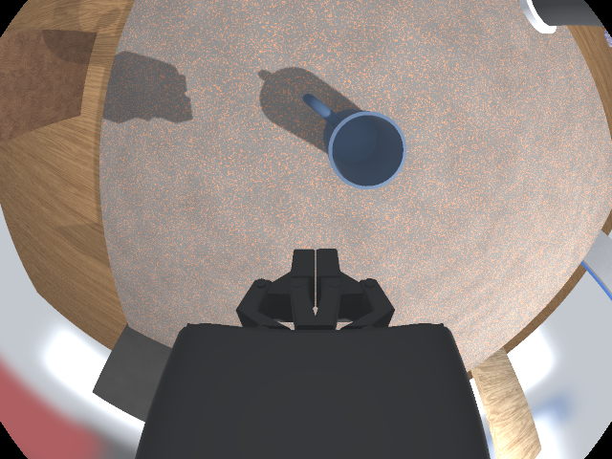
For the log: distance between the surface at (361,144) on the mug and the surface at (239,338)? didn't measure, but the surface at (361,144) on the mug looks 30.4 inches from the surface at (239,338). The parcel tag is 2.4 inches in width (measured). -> Roughly 9.3 inches
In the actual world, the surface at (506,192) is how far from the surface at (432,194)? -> Roughly 6 inches
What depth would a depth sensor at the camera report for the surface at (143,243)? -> Roughly 12.9 inches
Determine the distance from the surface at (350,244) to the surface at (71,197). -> Roughly 80.6 inches
